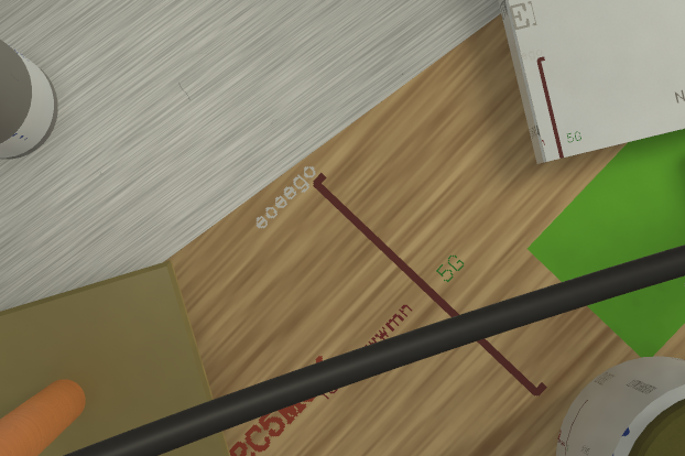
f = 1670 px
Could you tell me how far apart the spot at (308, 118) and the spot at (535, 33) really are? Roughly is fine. Approx. 0.1 metres.
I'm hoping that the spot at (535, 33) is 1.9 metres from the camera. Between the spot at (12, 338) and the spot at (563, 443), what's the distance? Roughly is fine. Approx. 0.24 metres.
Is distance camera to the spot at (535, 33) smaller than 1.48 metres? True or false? True.
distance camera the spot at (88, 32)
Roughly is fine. Approx. 0.72 metres.
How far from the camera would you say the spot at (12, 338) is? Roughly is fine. Approx. 0.7 metres.
